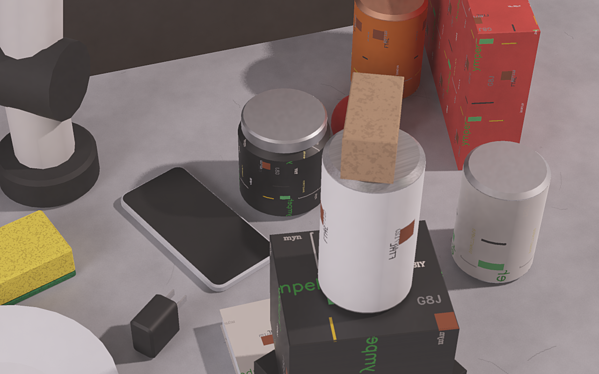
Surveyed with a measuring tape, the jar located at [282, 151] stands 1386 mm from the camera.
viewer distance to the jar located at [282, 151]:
1386 mm
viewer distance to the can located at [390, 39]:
1554 mm
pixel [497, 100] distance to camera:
1453 mm
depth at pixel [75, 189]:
1464 mm
